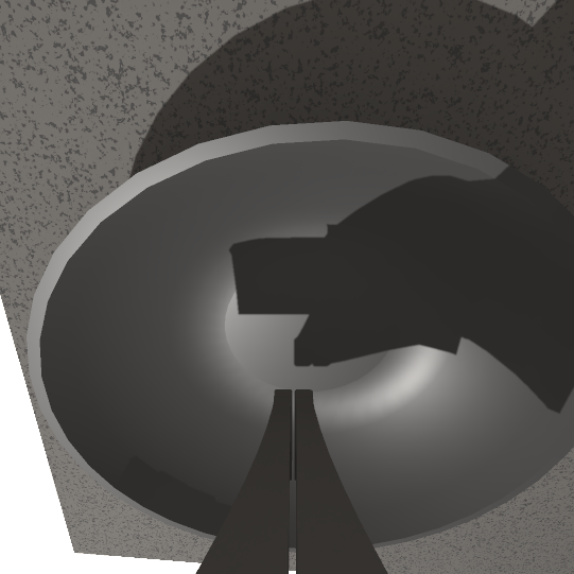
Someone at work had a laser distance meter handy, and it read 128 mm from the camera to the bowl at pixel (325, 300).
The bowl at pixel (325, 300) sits 128 mm from the camera.
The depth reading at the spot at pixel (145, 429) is 131 mm.
